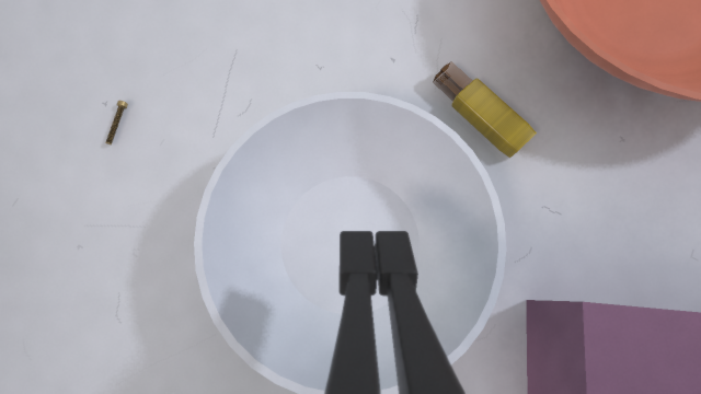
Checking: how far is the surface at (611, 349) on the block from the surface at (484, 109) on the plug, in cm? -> 11 cm
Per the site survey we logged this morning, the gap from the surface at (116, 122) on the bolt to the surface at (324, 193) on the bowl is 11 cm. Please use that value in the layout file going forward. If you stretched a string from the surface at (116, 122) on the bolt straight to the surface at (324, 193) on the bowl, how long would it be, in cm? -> 11 cm
